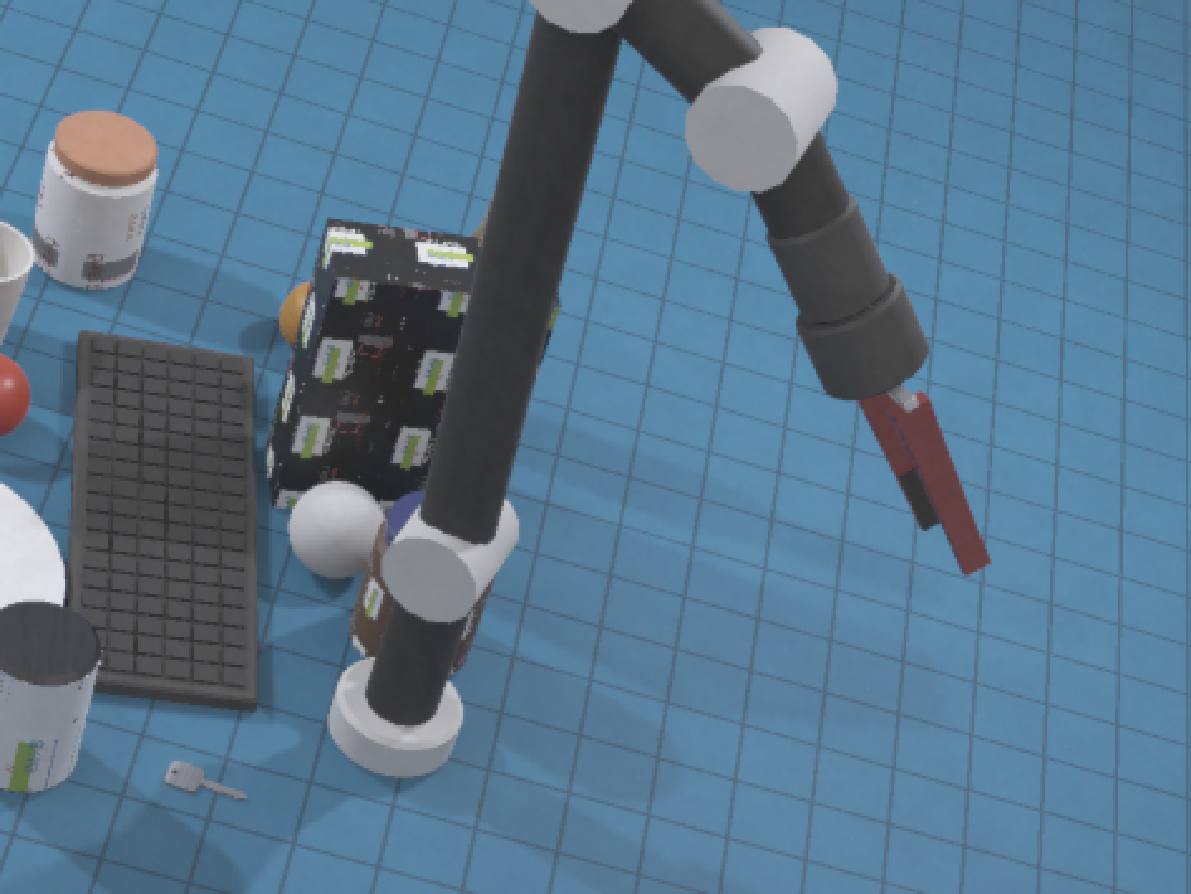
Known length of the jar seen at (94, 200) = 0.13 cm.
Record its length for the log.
About 0.13 metres, going by the photo. Is 0.13 cm a typo?
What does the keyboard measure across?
I'd say 0.13 metres.
